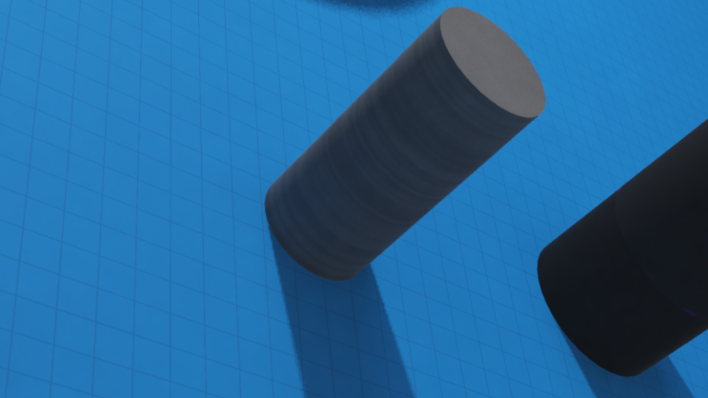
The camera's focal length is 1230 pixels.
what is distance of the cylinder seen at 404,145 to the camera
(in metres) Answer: 0.342 meters
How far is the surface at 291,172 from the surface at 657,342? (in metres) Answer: 0.154 meters
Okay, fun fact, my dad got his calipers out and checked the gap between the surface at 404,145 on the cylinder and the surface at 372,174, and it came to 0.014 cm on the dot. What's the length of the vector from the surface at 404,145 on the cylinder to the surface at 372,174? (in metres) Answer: I think there's been a mix-up: it looks like 0.014 meters, not 0.014 cm.
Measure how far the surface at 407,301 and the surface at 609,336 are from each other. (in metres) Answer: 0.086 meters
